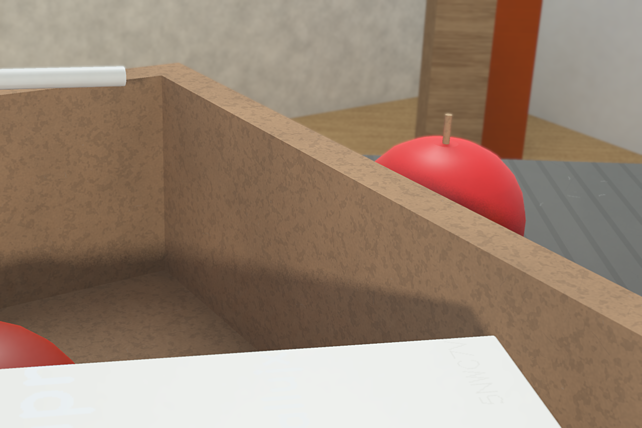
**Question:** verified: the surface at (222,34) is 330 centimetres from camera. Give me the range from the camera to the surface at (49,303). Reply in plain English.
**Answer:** The depth is 32.9 centimetres.

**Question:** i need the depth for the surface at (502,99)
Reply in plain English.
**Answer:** The depth is 291.6 centimetres.

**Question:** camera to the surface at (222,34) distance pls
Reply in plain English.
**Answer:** According to the information above, 330 centimetres.

